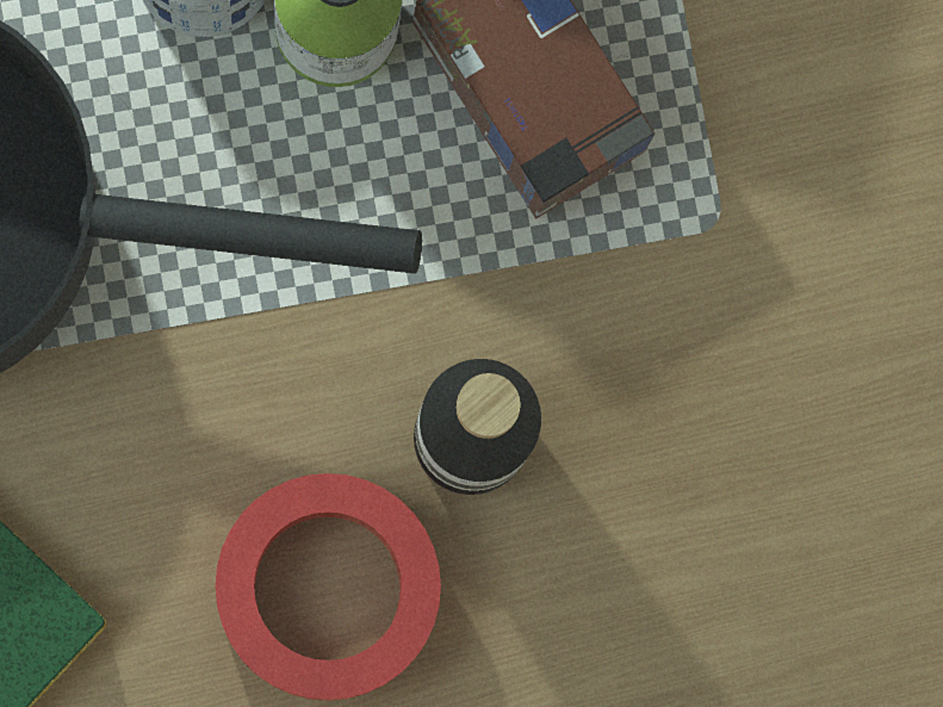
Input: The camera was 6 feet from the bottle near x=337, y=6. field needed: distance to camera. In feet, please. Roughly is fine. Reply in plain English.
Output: The depth is 6 feet.
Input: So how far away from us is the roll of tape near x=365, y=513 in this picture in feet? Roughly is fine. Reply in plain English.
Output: That's 6 feet.
